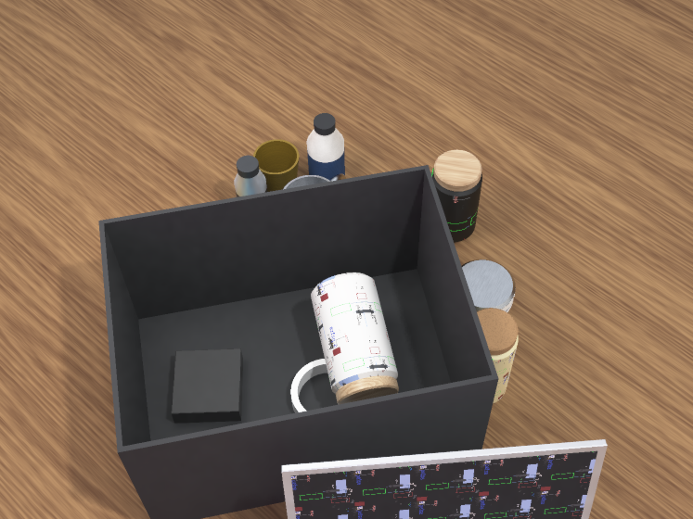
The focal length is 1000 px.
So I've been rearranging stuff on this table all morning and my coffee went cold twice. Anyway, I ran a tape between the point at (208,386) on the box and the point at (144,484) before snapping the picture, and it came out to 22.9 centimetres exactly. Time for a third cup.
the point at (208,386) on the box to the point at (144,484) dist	22.9 centimetres
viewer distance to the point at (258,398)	145.6 centimetres
